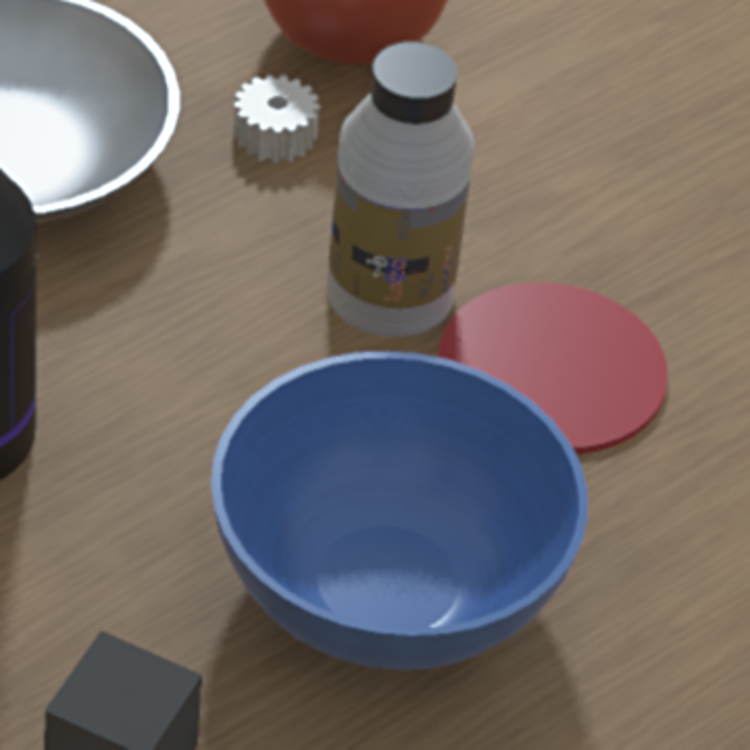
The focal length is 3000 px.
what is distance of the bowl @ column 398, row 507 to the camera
around 106.3 centimeters

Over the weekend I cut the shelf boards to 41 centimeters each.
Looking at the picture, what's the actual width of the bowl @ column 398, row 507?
around 12.4 centimeters

